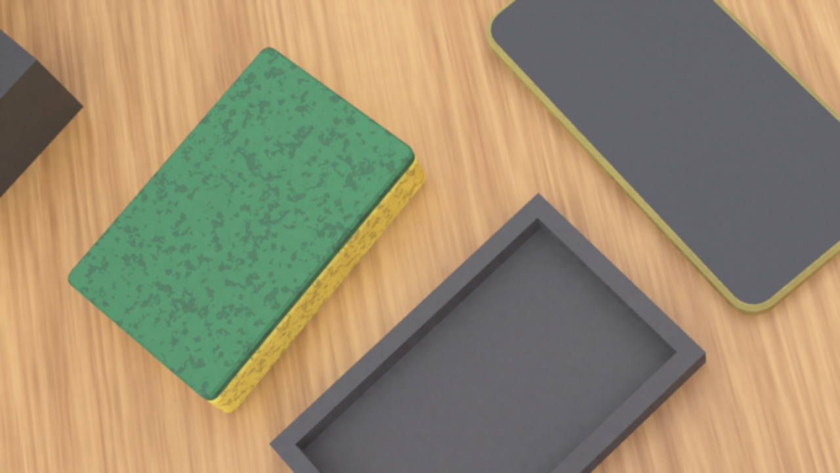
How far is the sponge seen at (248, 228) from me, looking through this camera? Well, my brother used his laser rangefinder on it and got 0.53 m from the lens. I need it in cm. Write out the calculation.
Distance ≈ 53.0 cm (as stated)
There's nothing to calculate: the depth is 53.0 cm.
